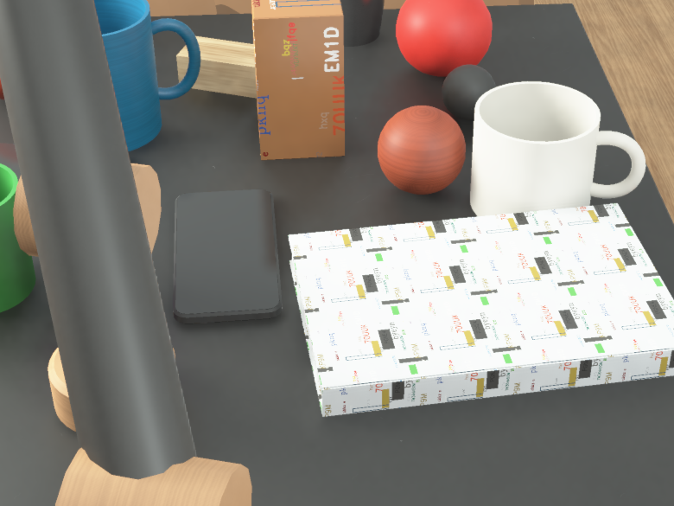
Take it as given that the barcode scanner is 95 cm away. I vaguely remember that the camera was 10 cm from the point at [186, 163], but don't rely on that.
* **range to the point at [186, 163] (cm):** 106.5
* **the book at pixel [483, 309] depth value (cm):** 87
